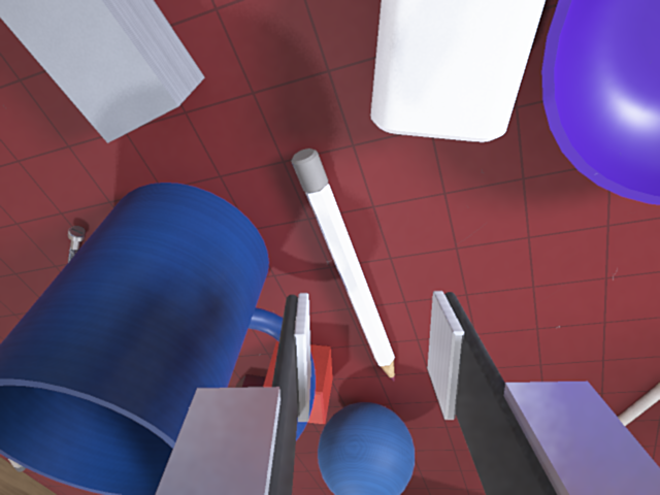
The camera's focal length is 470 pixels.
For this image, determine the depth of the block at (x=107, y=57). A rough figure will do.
14cm
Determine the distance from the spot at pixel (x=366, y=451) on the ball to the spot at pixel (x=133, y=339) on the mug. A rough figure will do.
16cm
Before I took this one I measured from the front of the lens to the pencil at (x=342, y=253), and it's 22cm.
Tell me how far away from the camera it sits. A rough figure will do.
22cm
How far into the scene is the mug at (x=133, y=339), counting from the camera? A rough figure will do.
16cm
